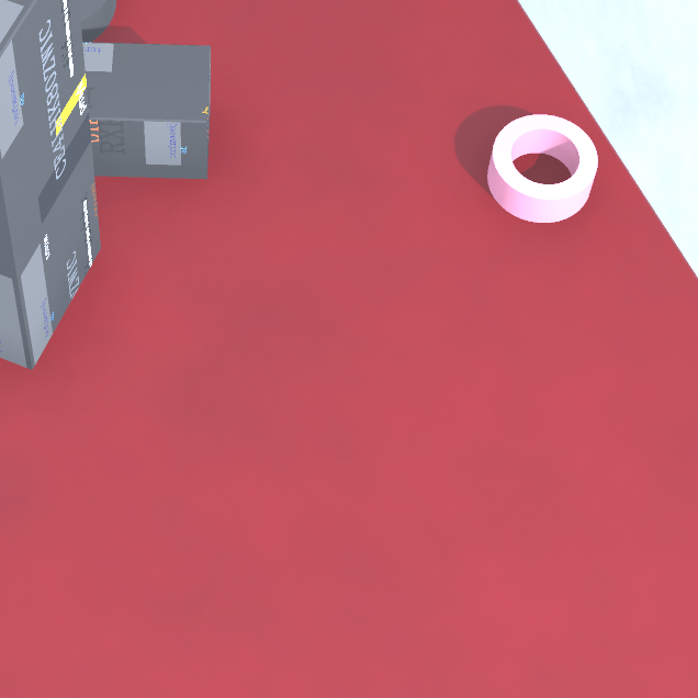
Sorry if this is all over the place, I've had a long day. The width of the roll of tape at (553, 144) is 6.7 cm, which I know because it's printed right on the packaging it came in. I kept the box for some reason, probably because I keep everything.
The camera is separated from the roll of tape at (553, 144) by 121.2 cm.
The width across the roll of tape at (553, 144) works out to 6.7 cm.
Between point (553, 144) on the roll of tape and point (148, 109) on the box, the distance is 26.9 cm.
